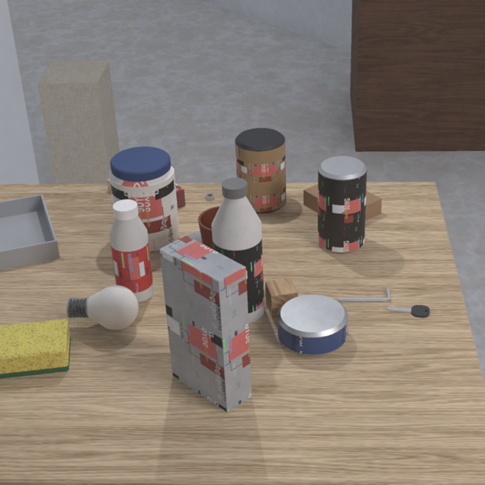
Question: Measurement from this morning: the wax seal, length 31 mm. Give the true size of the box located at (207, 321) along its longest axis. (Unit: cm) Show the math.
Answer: Depth ≈ 100.6 cm
Edge pixels: (201, 243), (217, 405)
Size in the image = √((217 - 201)² + (405 - 243)²) = 163 px
Focal length ≈ 930 px
Real size = depth · size in the image / focal length = 100.6 · 163 / 930 = 17.6 cm
